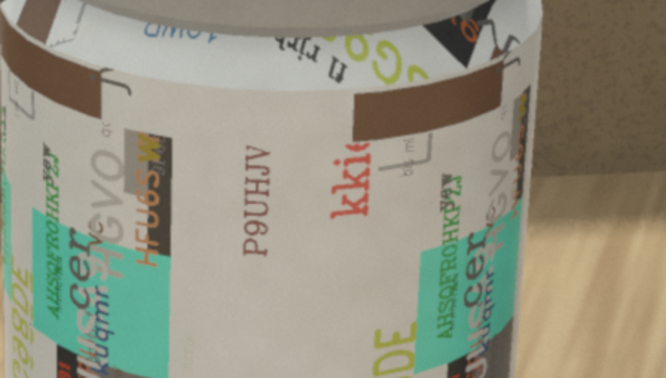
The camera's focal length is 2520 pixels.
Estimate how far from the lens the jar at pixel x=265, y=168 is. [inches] around 12.1 in
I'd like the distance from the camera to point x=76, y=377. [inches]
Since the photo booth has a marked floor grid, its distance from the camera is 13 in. 13 in
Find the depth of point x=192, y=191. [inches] around 12.3 in
